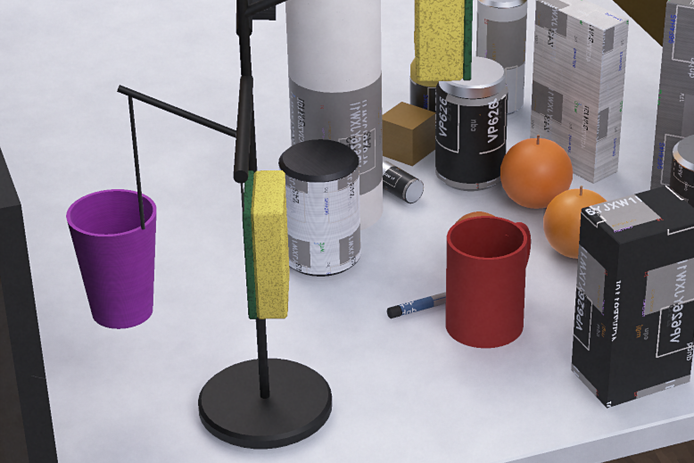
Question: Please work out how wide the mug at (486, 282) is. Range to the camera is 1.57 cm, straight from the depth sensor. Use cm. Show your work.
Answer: 1.57 cm can't be right, so I'll go by the picture.
Depth ≈ 157.5 cm
Endpoints: (446, 281), (524, 282)
Size in the image = √((524 − 446)² + (282 − 281)²) = 78 px
Focal length ≈ 1800 px
True size = depth × size in the image / focal length = 157.5 × 78 / 1800 = 6.8 cm
